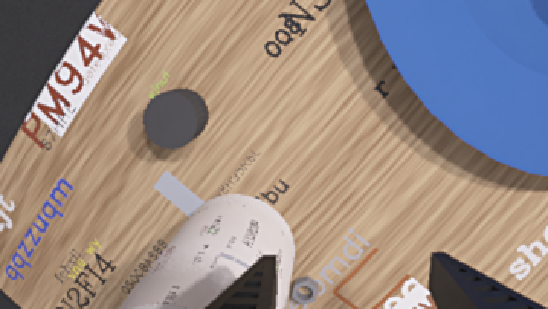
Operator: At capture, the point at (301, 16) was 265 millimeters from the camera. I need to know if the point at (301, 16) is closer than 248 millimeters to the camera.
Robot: No
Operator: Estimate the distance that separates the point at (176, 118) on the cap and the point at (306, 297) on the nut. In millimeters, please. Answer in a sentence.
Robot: Taking depth into account, the point at (176, 118) on the cap and the point at (306, 297) on the nut are 131 millimeters apart.
